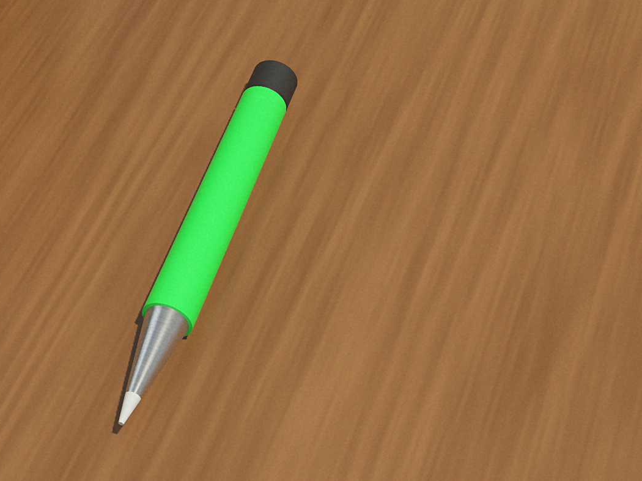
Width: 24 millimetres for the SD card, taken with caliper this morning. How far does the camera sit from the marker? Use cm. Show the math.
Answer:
Real size ≈ 1.2 cm
Opposite edges: (178, 233), (223, 254)
Size in the image = √((223 − 178)² + (254 − 233)²) = 50 px
Focal length ≈ 1300 px
Distance = focal length × real size ÷ size in the image = 1300 × 1.2 ÷ 50 = 31.2 cm
